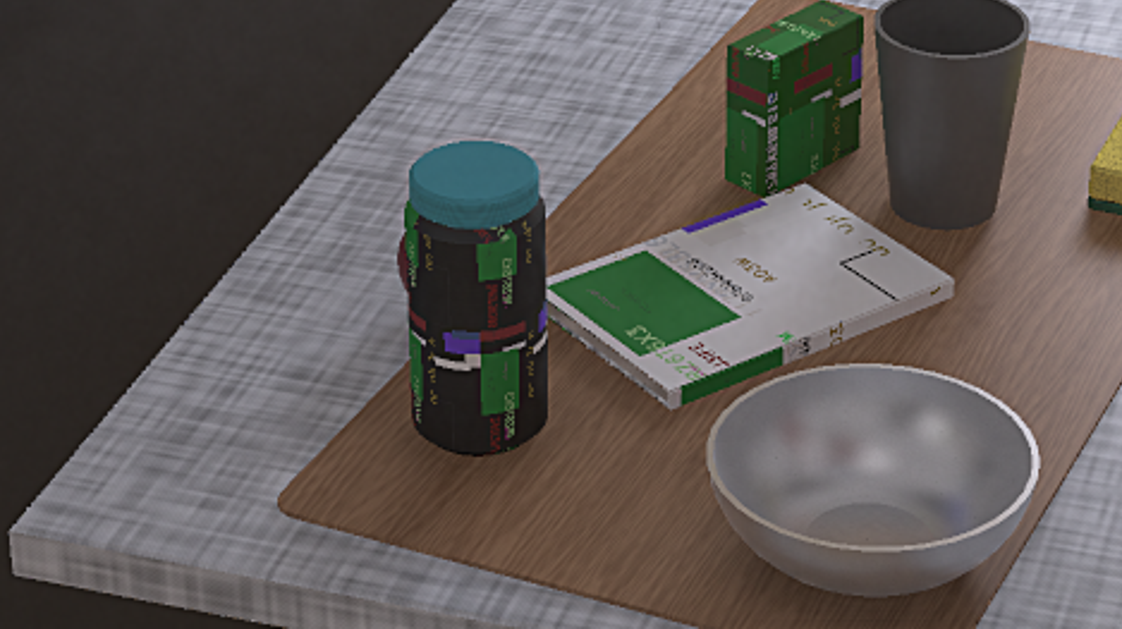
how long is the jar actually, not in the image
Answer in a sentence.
The longest visible dimension of the jar is 0.5 ft.
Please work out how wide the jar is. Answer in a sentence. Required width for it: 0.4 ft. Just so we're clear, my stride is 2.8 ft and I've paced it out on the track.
The jar has a width of 0.2 ft.
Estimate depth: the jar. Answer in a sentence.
The jar is at a depth of 4.8 ft.
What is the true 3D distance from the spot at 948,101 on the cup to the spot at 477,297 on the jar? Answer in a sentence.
The 3D distance between the spot at 948,101 on the cup and the spot at 477,297 on the jar comes to 1 ft.
